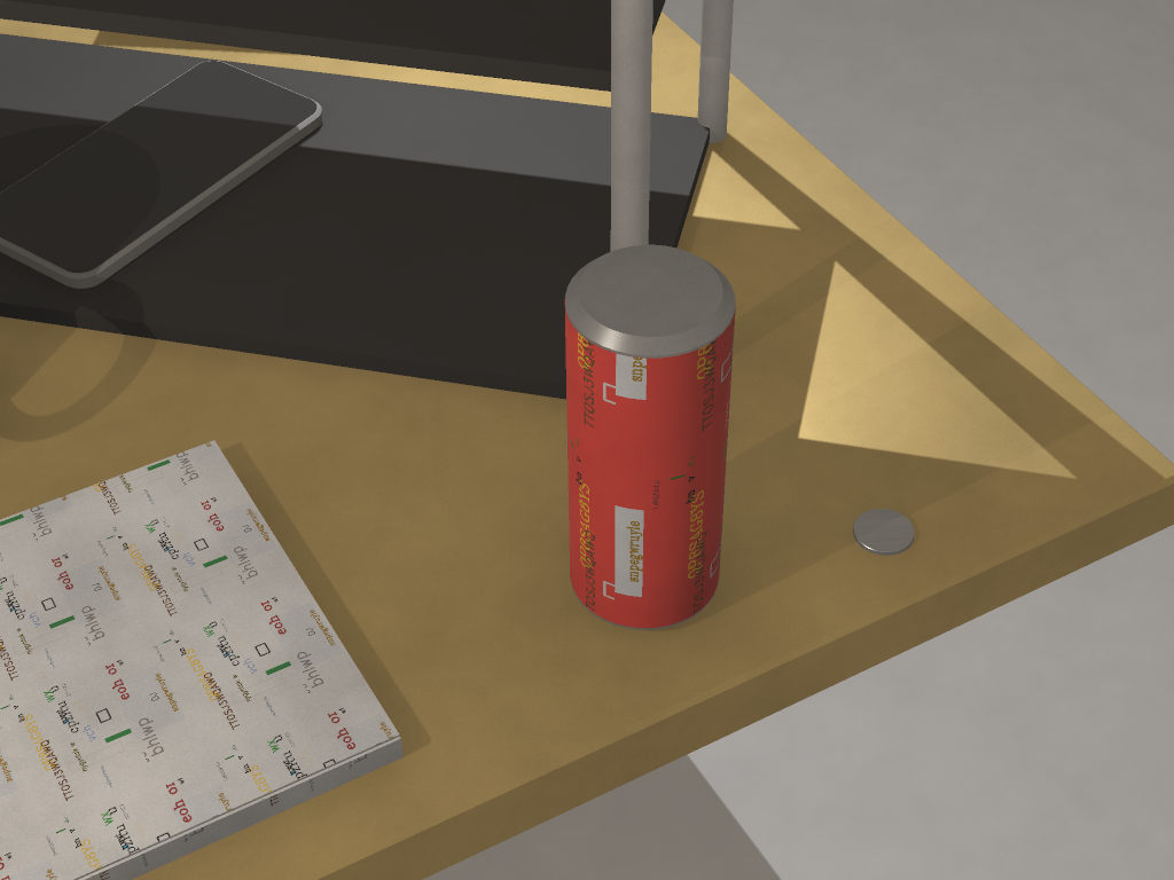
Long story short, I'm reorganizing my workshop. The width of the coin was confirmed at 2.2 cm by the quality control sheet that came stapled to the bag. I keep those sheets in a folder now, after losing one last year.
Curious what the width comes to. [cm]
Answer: 2.2cm
